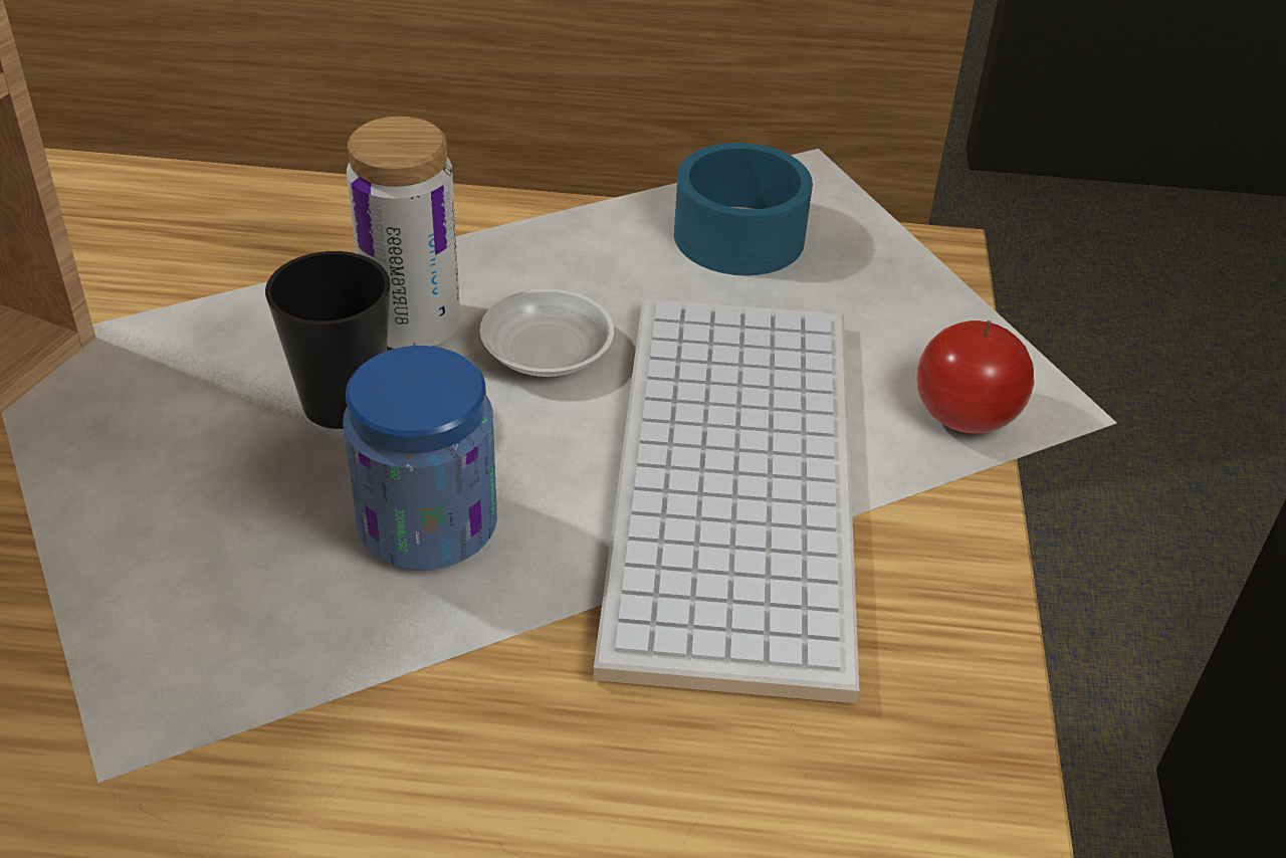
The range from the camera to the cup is 788 mm.
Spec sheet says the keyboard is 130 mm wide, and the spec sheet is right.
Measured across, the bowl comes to 83 mm.
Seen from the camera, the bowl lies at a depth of 916 mm.
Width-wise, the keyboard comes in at 130 mm.
